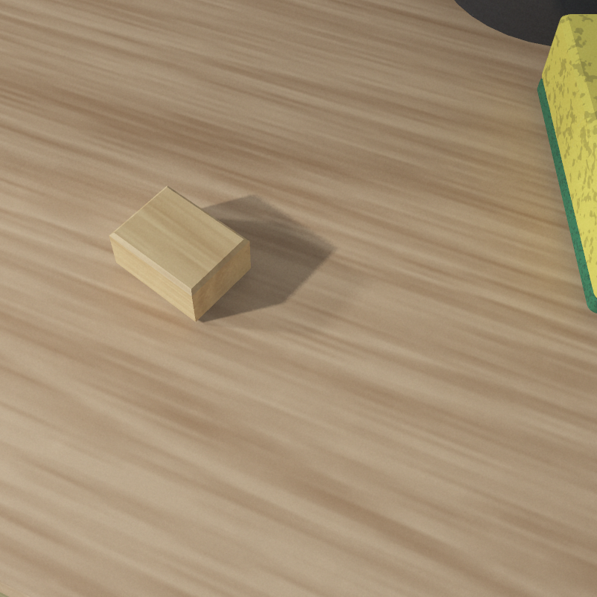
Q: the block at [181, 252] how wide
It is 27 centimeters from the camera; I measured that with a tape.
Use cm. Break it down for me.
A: Depth ≈ 27.0 cm (as stated)
Edges: (133, 214), (230, 287)
Size in the image = √((230 - 133)² + (287 - 214)²) = 121 px
Focal length ≈ 860 px
Actual size = depth · size in the image / focal length = 27.0 · 121 / 860 = 3.8 cm
